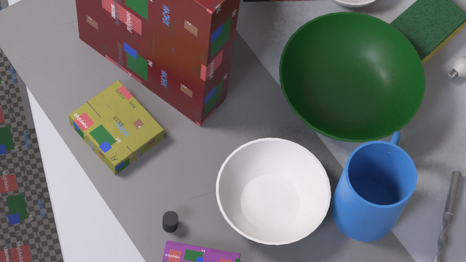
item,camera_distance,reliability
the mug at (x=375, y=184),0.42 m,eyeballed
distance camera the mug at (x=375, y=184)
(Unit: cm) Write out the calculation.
True size ≈ 13.5 cm
Edges: (349, 237), (401, 134)
Size in pixels = √((401 − 349)² + (237 − 134)²) = 115 px
Focal length ≈ 1110 px
Depth = focal length × true size ÷ size in pixels = 1110 × 13.5 ÷ 115 = 130.3 cm
